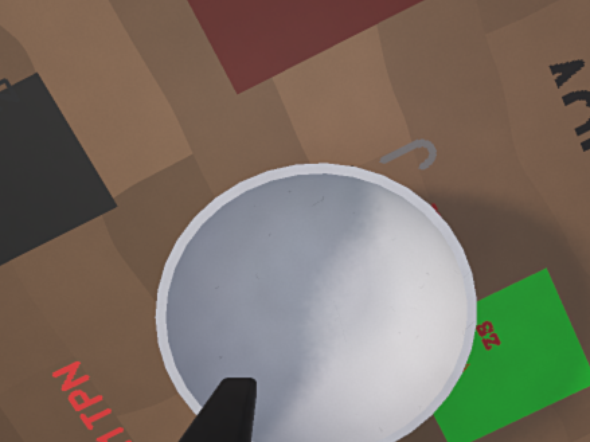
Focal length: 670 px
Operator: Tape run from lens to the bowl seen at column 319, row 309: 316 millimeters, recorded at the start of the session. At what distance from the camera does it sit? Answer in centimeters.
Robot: 31.6 centimetres
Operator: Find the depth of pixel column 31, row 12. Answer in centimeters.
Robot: 28.6 centimetres
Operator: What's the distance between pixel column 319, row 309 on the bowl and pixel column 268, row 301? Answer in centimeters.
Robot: 2.4 centimetres
